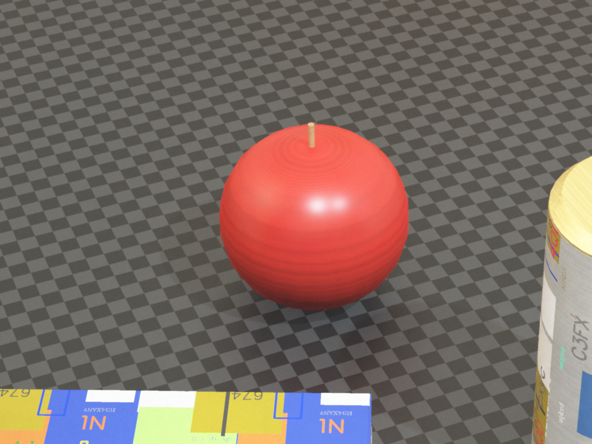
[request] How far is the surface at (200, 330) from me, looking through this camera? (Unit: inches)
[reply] In camera coordinates, the surface at (200, 330) has a depth of 28 inches.
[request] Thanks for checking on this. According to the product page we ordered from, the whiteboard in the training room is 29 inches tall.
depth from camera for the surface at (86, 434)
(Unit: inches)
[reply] The camera is separated from the surface at (86, 434) by 20 inches.
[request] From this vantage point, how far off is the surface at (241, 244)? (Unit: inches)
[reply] The distance from the camera to the surface at (241, 244) is 27 inches.
